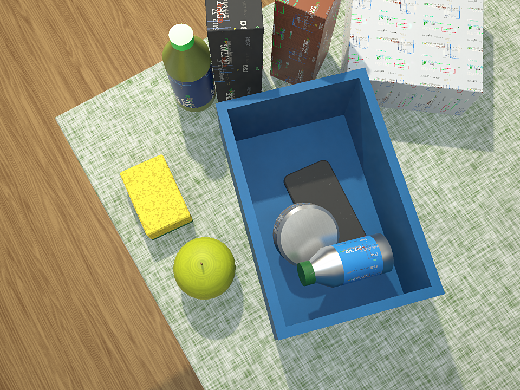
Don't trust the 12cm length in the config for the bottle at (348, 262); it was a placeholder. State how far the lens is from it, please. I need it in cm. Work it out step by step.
Real span ≈ 12.2 cm
Opposite edges: (298, 275), (392, 250)
Apparent span = √((392 - 298)² + (275 - 250)²) = 97 px
Focal length ≈ 520 px
Distance from the camera = focal length · real span / apparent span = 520 · 12.2 / 97 = 65.4 cm
